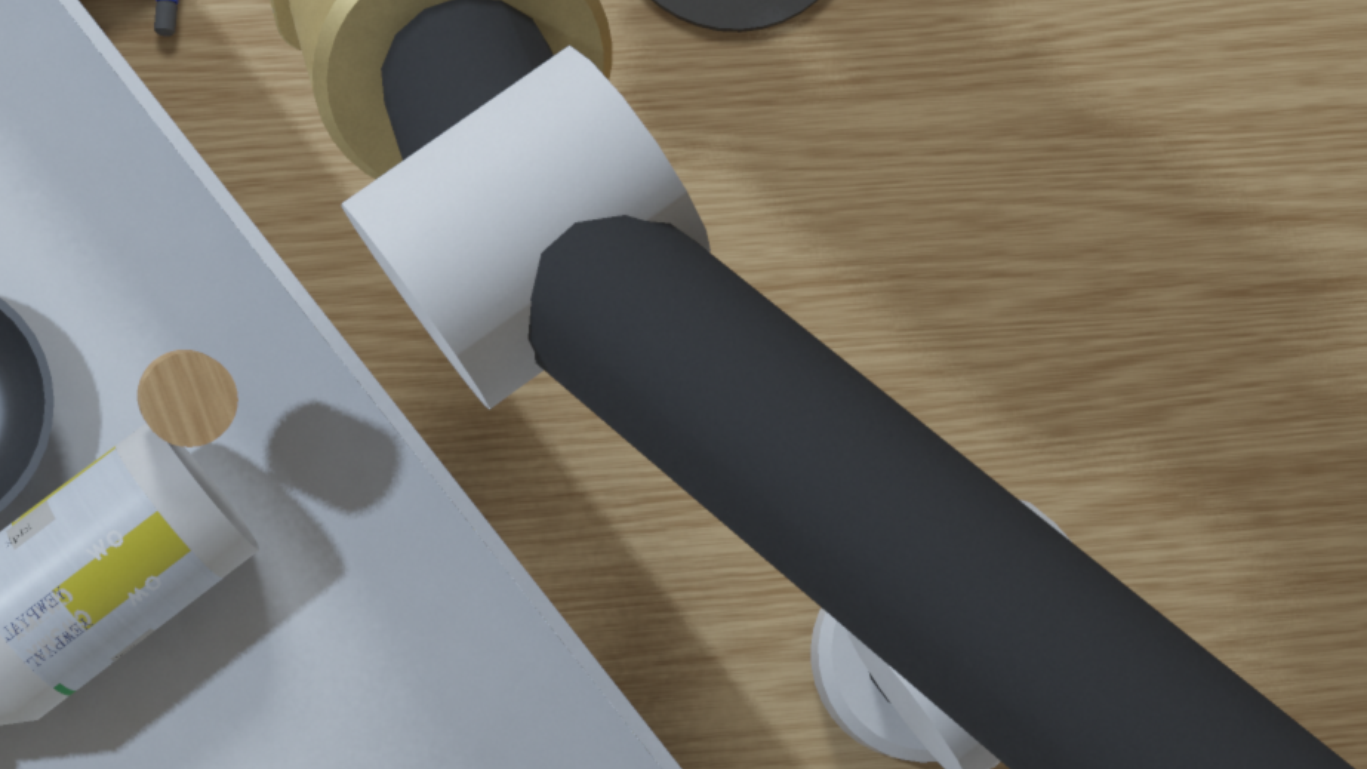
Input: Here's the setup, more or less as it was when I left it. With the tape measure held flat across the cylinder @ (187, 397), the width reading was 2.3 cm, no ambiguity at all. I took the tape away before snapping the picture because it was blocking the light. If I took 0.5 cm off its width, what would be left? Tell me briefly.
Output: It works out to 1.8 cm.
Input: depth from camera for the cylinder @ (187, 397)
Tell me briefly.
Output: 50.5 cm from the camera.
